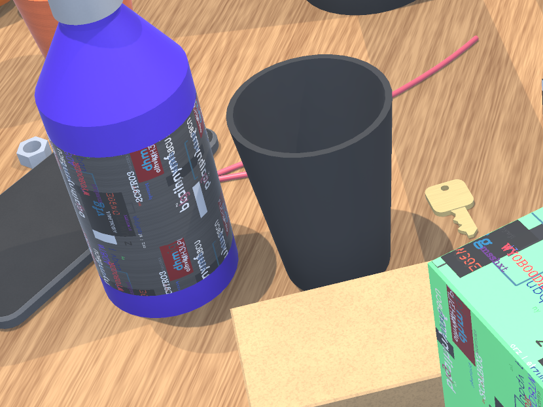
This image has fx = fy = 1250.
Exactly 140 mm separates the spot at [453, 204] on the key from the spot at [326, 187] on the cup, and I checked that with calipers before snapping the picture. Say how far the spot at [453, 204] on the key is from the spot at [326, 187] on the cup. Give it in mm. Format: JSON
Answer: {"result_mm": 140}
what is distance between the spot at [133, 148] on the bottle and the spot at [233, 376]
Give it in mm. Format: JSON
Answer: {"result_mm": 147}
